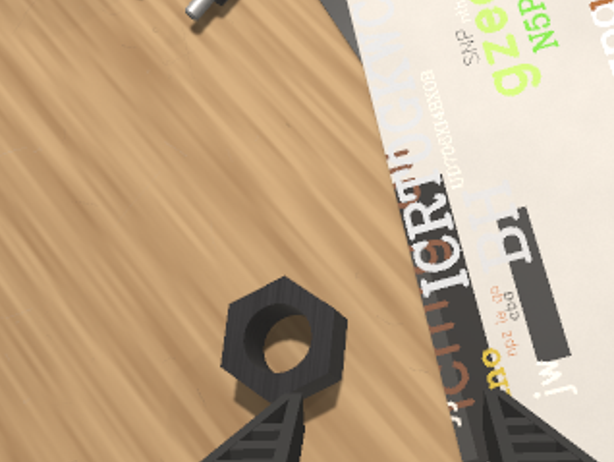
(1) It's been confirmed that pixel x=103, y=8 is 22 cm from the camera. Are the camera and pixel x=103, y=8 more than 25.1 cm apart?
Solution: no
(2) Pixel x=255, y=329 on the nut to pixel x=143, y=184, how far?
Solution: 5.6 cm
